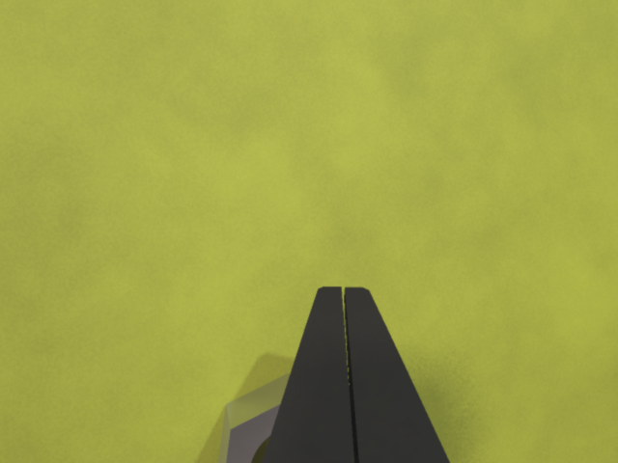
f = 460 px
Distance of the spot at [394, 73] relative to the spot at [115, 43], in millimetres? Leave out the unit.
92
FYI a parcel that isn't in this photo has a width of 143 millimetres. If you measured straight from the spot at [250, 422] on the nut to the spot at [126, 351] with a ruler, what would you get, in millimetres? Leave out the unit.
44
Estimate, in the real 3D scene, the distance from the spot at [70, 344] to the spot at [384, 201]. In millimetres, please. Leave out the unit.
110
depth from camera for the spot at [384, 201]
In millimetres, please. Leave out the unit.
162
